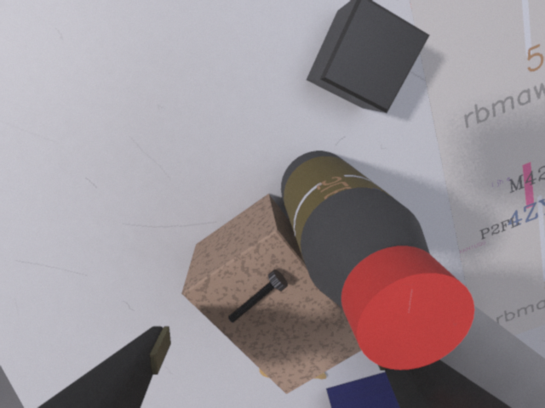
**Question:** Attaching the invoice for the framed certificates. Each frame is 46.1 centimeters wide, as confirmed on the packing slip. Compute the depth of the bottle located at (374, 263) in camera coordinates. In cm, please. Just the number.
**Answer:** 8.1

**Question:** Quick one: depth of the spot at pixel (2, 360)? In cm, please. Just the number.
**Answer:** 20.7

